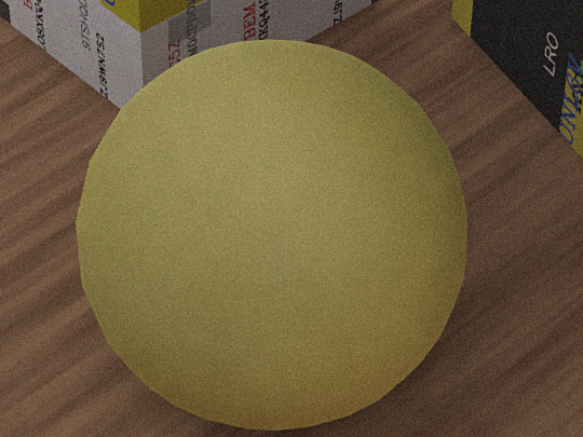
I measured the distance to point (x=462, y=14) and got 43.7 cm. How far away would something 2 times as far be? 87.4 cm
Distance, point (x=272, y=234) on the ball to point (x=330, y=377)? 2.7 cm
